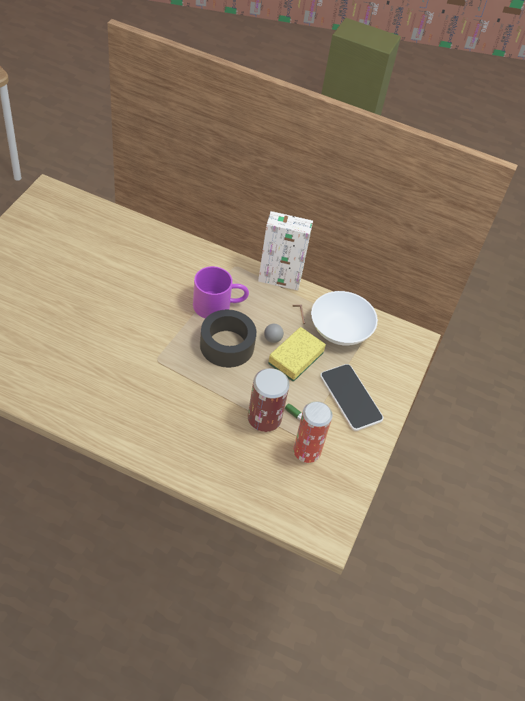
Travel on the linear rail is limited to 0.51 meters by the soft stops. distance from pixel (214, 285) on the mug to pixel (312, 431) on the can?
Approximately 0.45 meters

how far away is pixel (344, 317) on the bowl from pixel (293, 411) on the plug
Approximately 0.28 meters

